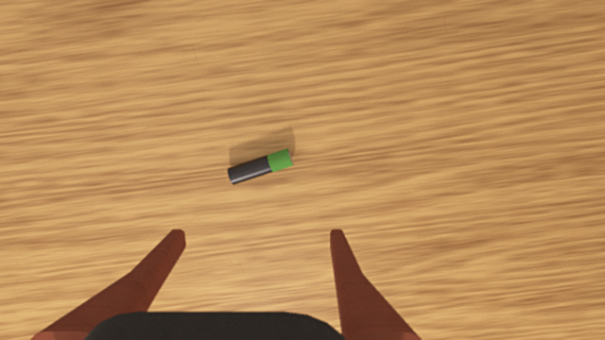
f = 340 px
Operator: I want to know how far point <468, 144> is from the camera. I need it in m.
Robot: 0.274 m
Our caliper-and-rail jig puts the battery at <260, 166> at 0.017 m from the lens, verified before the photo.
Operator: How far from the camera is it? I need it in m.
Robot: That 0.017 m doesn't fit this picture. I'd estimate 0.26 m.
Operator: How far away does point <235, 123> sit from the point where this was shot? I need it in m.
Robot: 0.263 m
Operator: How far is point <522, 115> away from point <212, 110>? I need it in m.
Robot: 0.24 m
